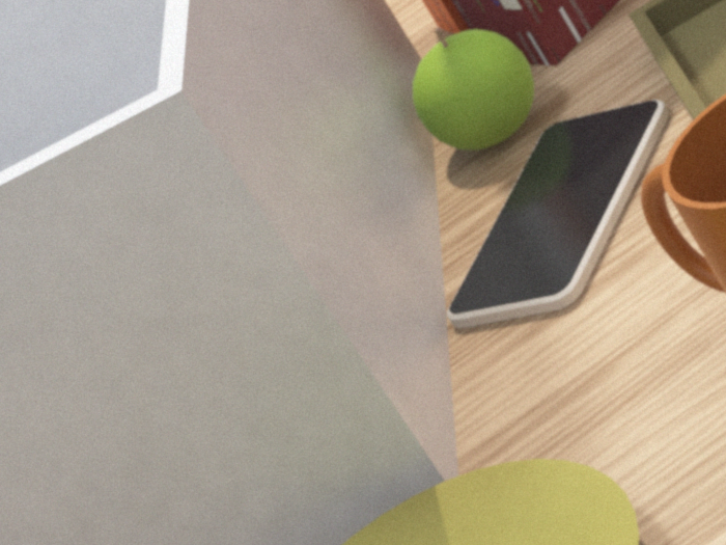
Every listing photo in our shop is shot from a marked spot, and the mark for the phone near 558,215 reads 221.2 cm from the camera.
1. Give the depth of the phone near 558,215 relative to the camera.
221.2 cm
